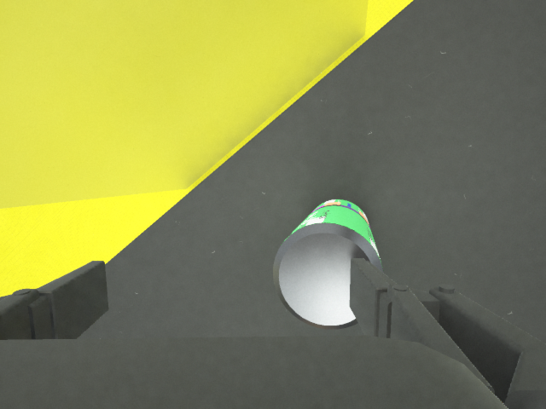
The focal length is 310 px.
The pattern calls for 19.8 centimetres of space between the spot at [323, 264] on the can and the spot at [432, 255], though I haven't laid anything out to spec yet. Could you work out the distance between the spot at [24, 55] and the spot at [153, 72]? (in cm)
around 19.3 centimetres
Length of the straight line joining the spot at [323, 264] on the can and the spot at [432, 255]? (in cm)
around 15.8 centimetres
